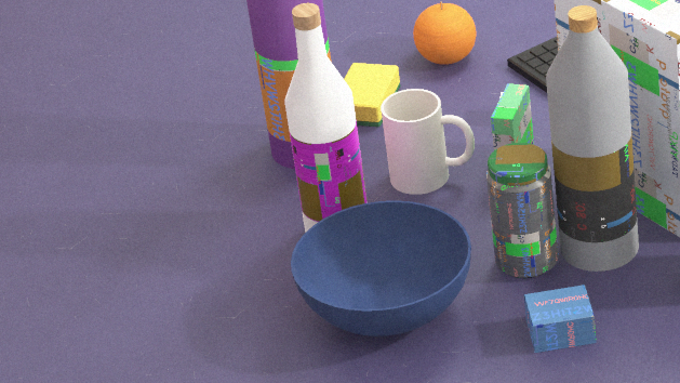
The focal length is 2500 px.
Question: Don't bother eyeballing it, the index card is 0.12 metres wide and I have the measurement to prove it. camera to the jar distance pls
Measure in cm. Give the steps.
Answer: True span: about 7.1 cm
Endpoints: (489, 213), (554, 207)
Span in the image = sqrt((554 - 489)^2 + (213 - 207)^2) = 65 px
Depth = focal length * true span / span in the image = 2500 * 7.1 / 65 = 273.1 cm
